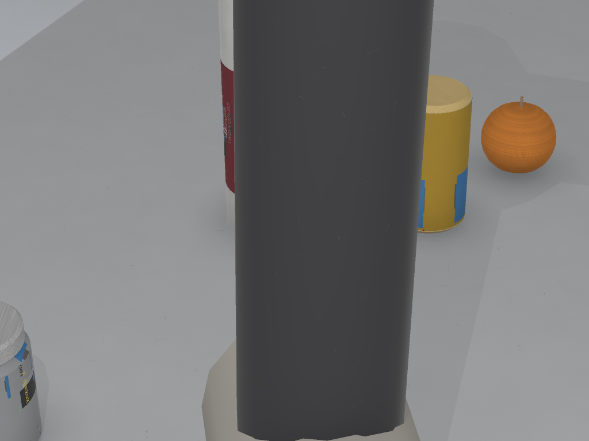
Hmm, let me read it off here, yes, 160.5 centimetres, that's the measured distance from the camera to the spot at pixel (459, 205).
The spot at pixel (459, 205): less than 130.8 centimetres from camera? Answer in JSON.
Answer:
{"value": false}
